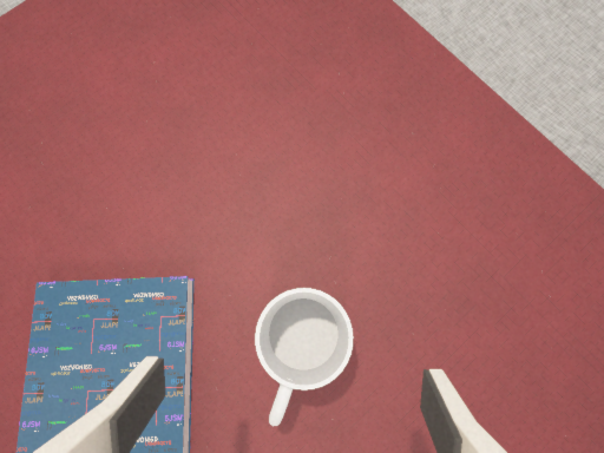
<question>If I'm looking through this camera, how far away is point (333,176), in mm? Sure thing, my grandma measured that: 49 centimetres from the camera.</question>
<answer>490</answer>
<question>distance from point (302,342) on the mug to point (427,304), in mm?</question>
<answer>152</answer>
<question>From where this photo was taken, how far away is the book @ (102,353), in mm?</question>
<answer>413</answer>
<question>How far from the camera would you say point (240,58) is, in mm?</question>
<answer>530</answer>
